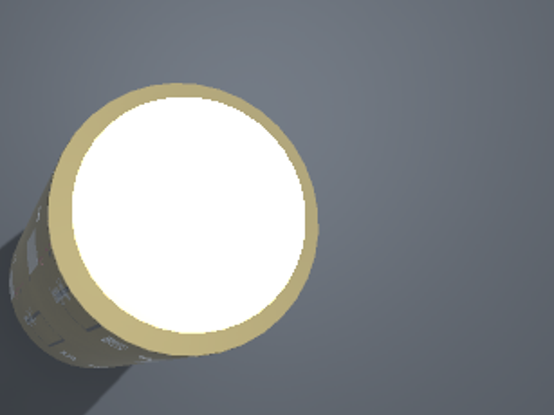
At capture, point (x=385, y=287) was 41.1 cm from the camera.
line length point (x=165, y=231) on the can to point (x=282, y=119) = 19 cm
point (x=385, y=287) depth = 41.1 cm
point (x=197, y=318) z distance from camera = 22.6 cm
